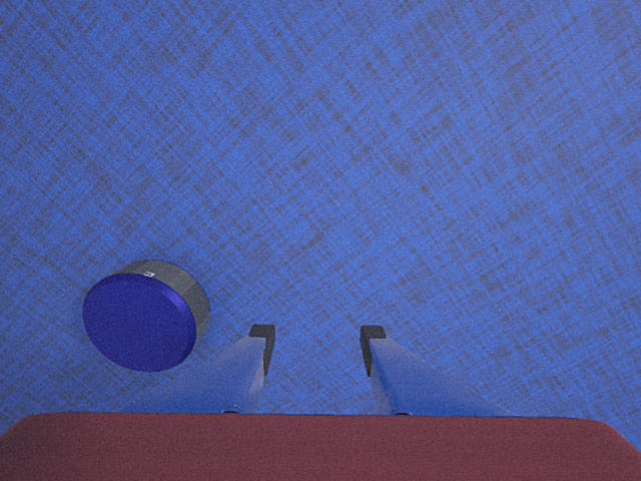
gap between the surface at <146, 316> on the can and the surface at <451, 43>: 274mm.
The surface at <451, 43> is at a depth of 178mm.
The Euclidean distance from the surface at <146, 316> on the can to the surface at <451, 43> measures 274mm.
